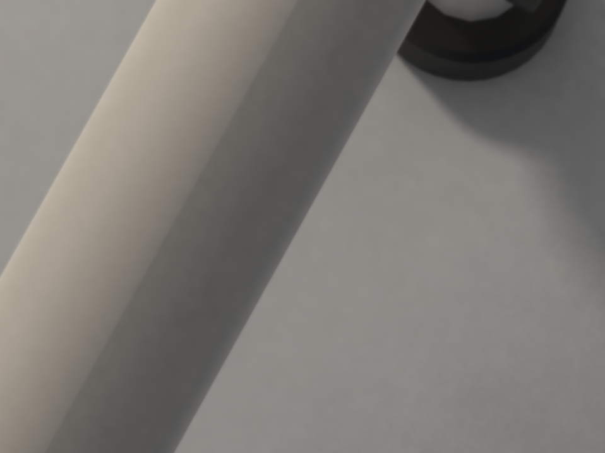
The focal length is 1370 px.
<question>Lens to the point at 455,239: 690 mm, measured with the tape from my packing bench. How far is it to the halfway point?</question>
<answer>345 mm</answer>
